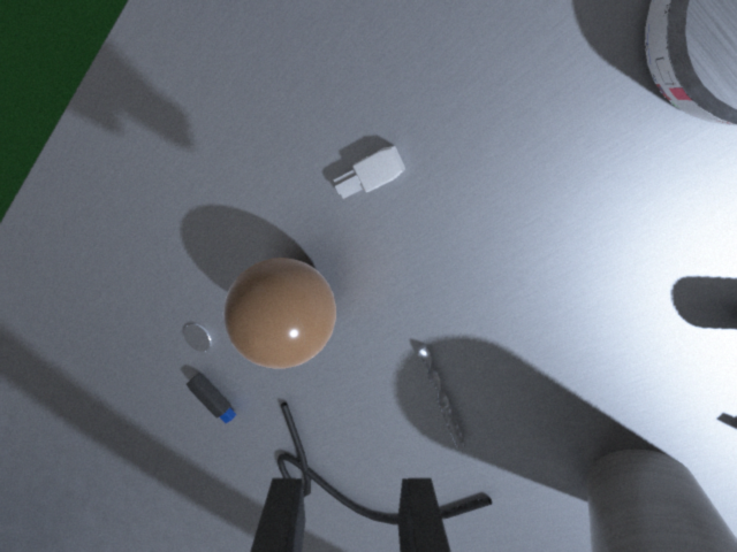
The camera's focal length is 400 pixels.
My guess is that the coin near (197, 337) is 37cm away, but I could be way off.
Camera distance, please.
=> 32cm
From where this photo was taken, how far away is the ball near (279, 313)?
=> 21cm
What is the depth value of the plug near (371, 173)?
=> 22cm
